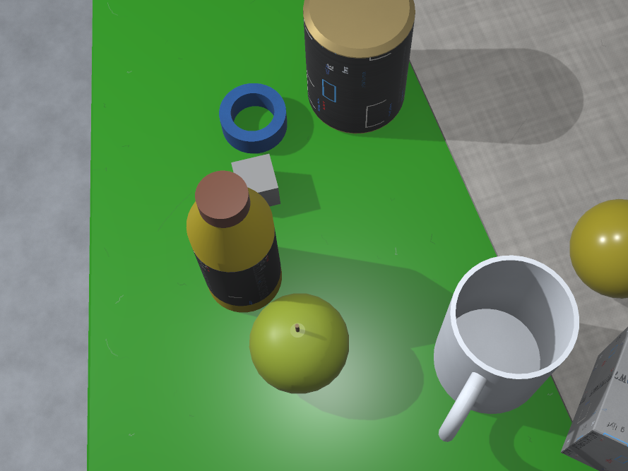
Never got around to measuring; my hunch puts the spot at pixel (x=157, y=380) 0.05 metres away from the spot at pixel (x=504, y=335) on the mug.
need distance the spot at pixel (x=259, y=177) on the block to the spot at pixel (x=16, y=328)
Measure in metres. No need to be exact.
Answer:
0.93 metres
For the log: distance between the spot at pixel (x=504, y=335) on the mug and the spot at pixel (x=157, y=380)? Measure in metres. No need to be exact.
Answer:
0.24 metres
